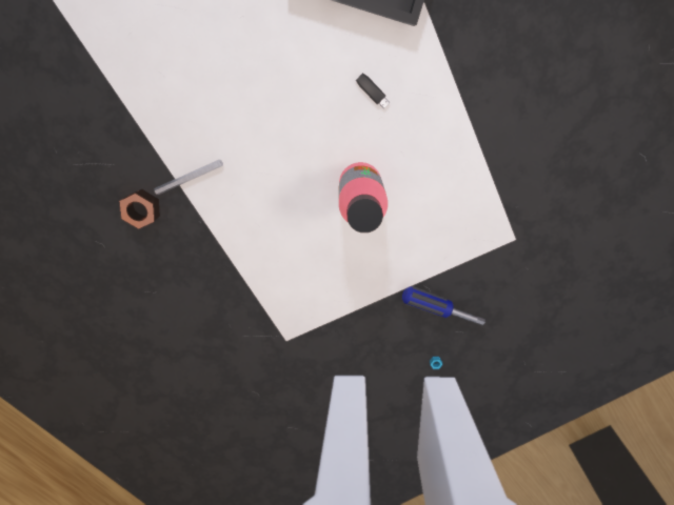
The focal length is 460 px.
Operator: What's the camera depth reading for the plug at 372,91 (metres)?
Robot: 0.421 metres.
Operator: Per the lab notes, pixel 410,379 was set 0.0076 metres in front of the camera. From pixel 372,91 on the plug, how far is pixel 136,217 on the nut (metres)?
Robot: 0.268 metres.
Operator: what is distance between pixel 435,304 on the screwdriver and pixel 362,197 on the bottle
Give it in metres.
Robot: 0.184 metres.
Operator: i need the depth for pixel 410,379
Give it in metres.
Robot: About 0.567 metres, going by the photo. Is 0.0076 metres a typo?
